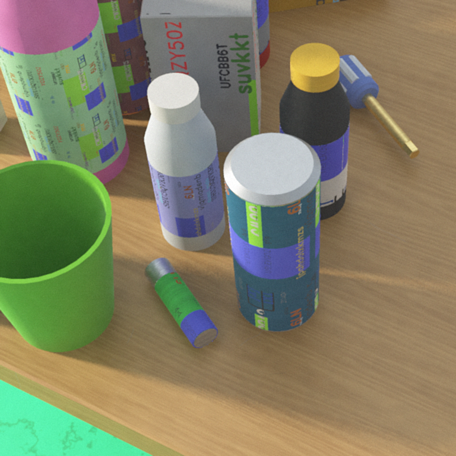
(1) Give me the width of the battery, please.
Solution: 17 millimeters.
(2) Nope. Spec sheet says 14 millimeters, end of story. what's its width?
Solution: 14 millimeters.
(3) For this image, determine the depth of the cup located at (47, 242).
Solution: 488 millimeters.
